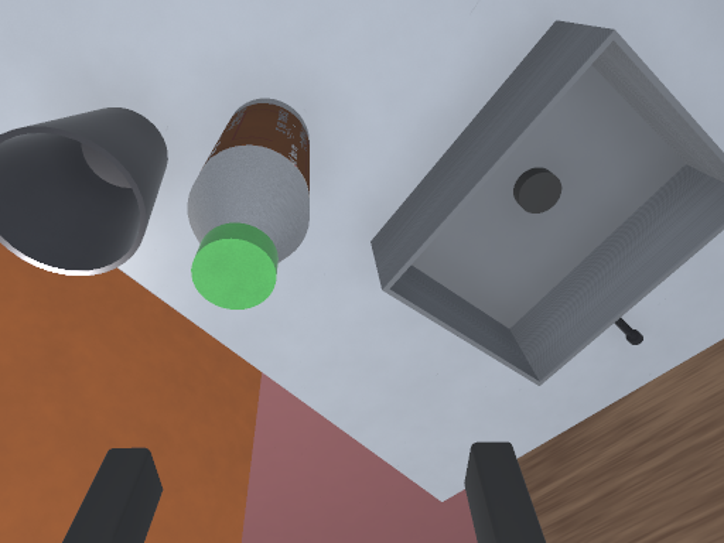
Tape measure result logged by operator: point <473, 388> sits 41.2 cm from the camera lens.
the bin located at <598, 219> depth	33.7 cm
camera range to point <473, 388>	41.2 cm
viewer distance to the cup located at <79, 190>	27.1 cm
